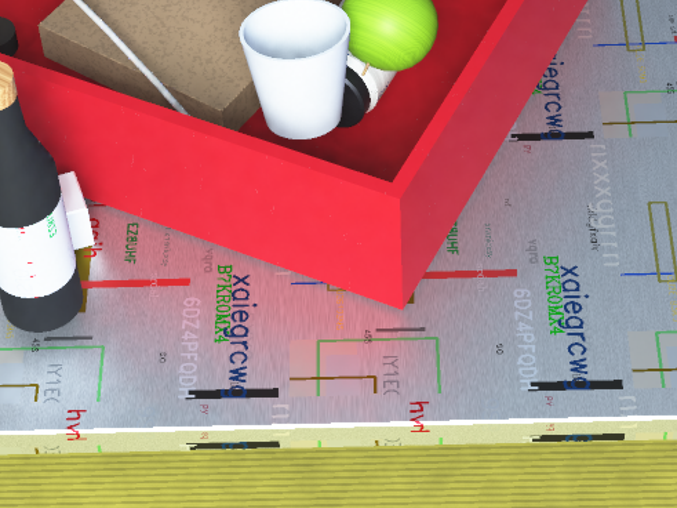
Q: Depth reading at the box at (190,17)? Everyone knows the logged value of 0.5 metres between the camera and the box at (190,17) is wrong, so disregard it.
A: 1.64 metres
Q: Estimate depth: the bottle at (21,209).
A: 1.39 metres
